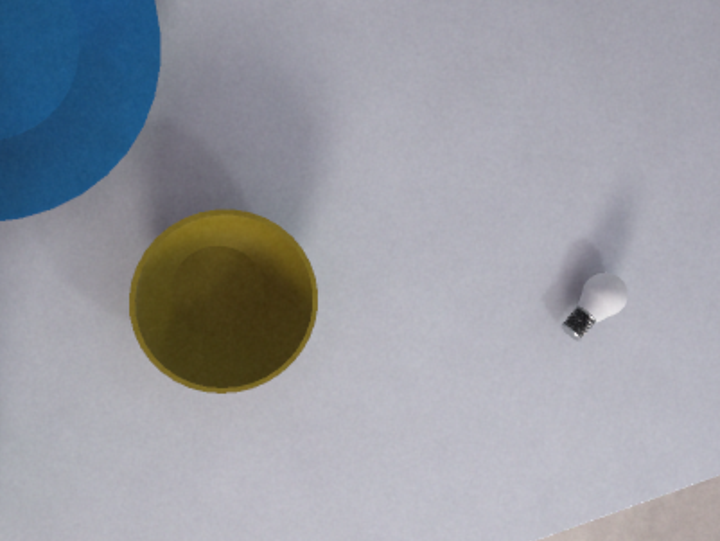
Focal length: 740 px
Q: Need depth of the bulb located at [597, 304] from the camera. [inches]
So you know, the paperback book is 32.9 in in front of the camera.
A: 19.4 in
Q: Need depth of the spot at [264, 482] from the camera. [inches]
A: 18.3 in
